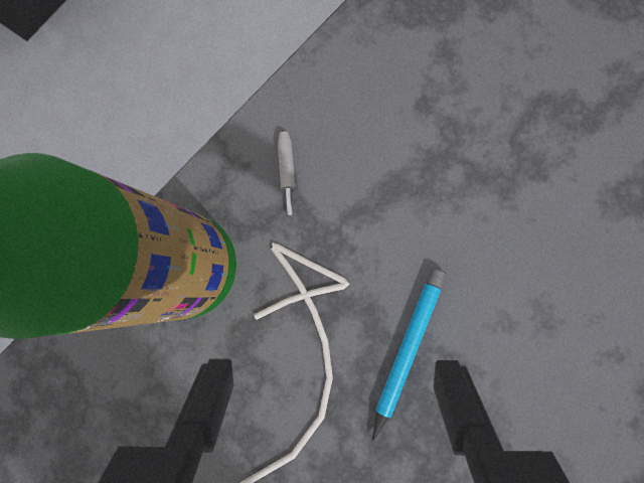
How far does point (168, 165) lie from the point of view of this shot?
Roughly 1266 mm.
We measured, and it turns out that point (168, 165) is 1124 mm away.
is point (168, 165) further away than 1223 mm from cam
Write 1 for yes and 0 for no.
0
